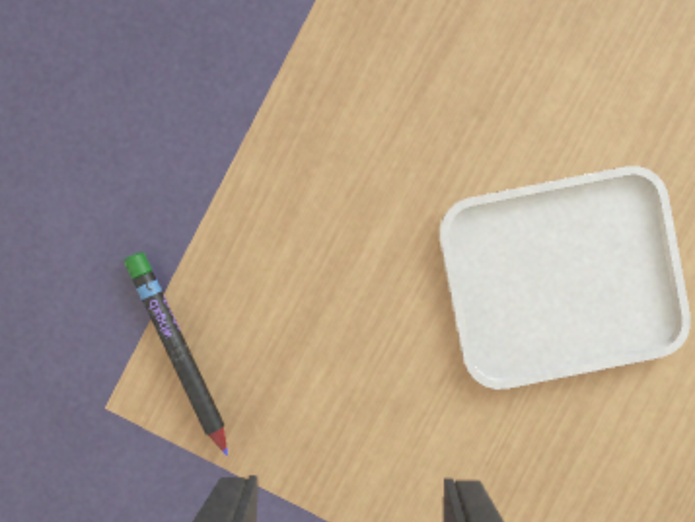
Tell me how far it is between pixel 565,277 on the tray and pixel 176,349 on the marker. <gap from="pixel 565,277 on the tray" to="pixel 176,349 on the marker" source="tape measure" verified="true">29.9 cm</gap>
29.9 cm
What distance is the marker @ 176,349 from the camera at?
52 cm
